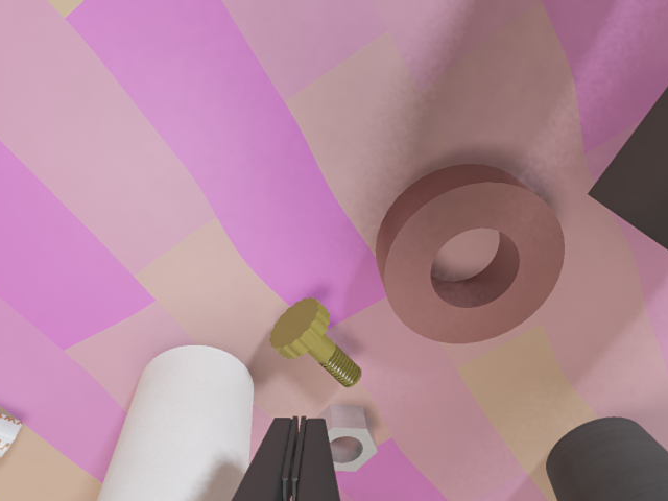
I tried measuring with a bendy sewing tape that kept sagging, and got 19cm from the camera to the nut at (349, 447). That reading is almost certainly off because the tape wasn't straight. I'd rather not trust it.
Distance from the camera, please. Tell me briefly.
23.3cm from the camera.
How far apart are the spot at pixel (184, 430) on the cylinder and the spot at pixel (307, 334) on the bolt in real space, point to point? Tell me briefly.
Approximately 5cm.
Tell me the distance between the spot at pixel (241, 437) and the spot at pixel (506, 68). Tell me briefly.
Somewhere around 15.4cm.
